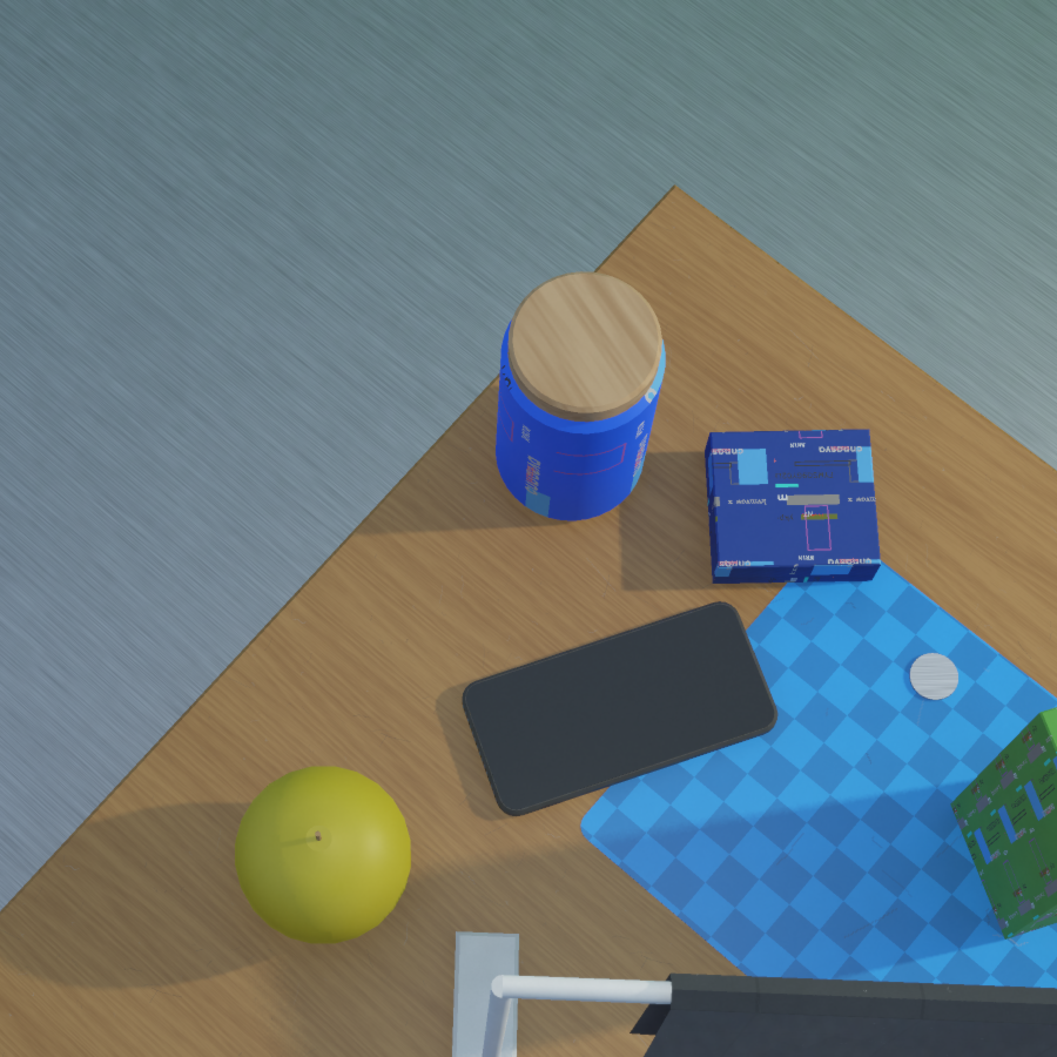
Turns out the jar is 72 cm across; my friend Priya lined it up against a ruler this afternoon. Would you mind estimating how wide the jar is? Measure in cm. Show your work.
72 cm can't be right, so I'll go by the picture.
Depth ~ 106.1 cm
Endpoints: (500, 389), (657, 402)
Span in the image = sqrt((657 - 500)**2 + (402 - 389)**2) = 158 px
Focal length ~ 2310 px
Real span = depth * span in the image / focal length = 106.1 * 158 / 2310 = 7.3 cm
